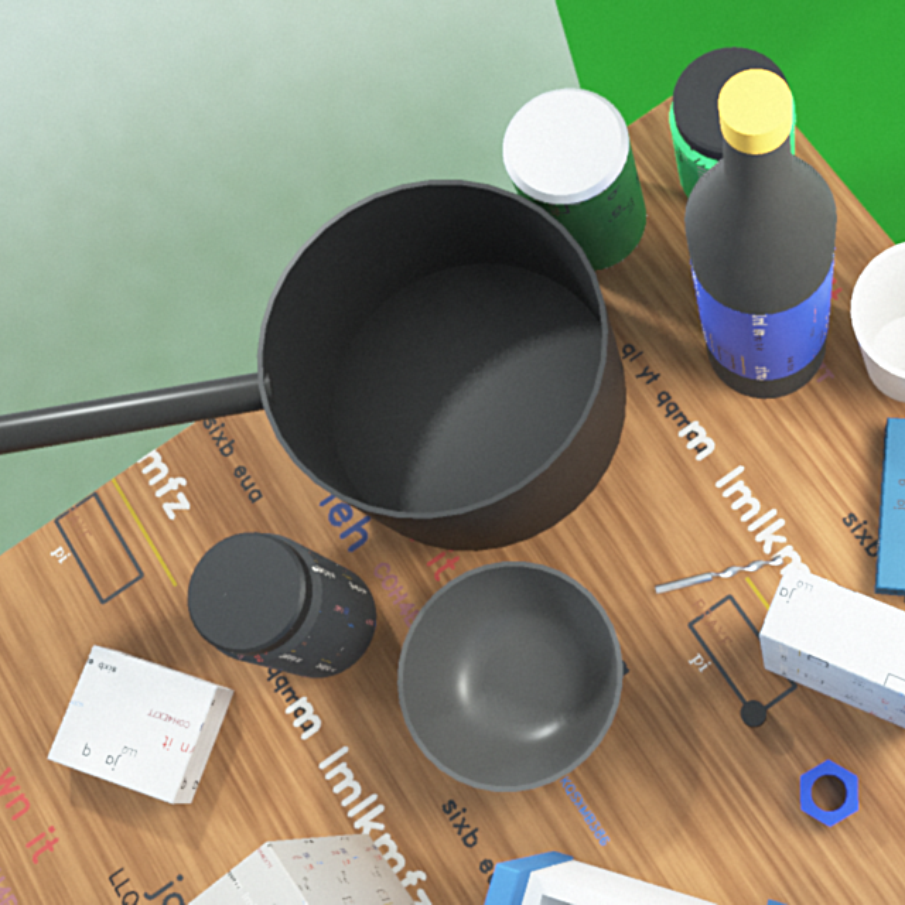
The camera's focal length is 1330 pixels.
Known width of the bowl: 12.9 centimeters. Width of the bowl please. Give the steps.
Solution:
True size ≈ 12.9 cm (given)
There's nothing to calculate: the width is 12.9 cm.
